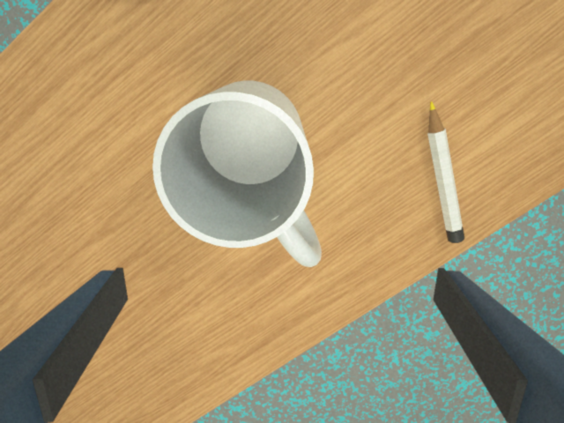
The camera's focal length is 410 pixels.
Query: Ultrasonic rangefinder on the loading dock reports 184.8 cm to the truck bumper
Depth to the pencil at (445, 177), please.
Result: 25.3 cm
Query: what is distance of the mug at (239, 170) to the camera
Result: 25.7 cm
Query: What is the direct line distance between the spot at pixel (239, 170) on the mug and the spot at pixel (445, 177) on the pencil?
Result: 12.7 cm
